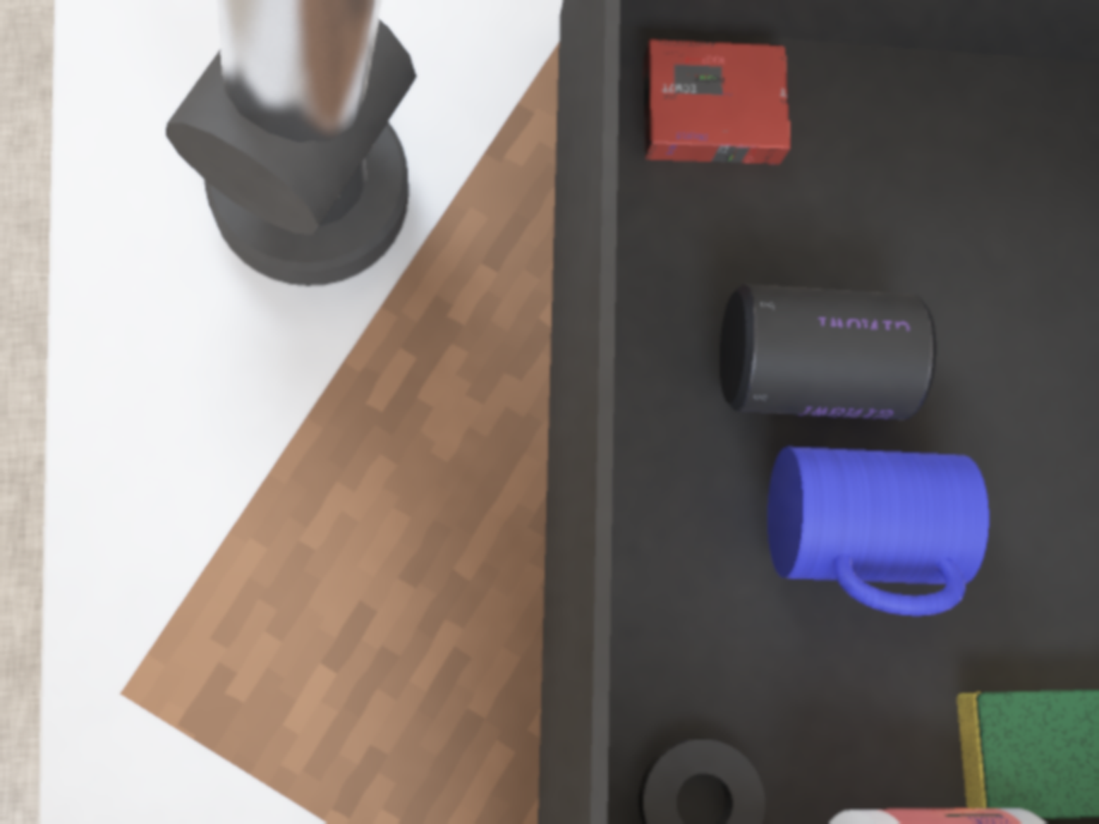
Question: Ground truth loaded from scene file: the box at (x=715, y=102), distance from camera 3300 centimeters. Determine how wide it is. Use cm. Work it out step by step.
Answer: 3300 centimeters can't be right, so I'll go by the picture.
Depth ≈ 80.3 cm
Edge pixels: (645, 99), (787, 104)
Apparent span = √((787 − 645)² + (104 − 99)²) = 142 px
Focal length ≈ 1290 px
Real span = depth × apparent span / focal length = 80.3 × 142 / 1290 = 8.8 cm
